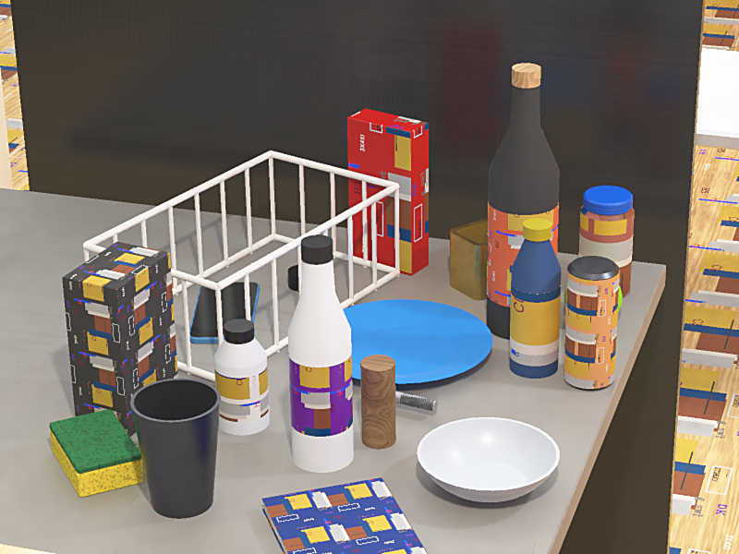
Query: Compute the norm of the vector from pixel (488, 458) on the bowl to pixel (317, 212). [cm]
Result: 71
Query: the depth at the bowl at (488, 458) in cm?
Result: 179
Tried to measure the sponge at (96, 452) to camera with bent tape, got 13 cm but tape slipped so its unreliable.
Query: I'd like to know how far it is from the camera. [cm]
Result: 176
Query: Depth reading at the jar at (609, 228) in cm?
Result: 207
